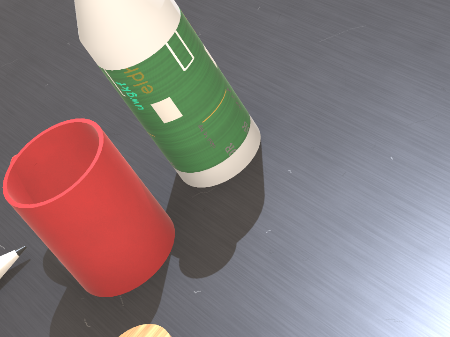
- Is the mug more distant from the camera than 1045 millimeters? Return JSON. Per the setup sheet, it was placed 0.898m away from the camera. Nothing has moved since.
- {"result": false}
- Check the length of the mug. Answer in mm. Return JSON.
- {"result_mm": 138}
